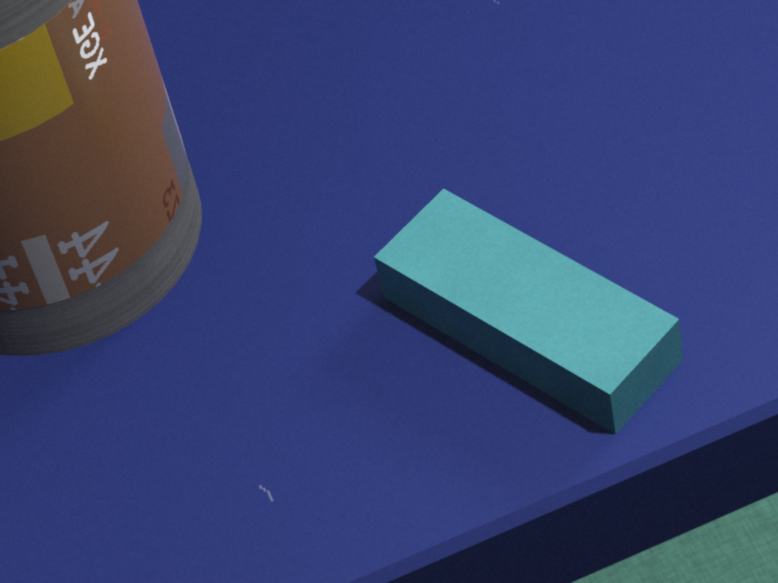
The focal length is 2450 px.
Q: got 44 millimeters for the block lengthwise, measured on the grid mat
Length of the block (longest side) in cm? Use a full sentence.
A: The span of the block along its longest direction is 4.4 cm.
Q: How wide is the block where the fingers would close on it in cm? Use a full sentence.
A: Edge to edge, the block spans 1.8 cm.
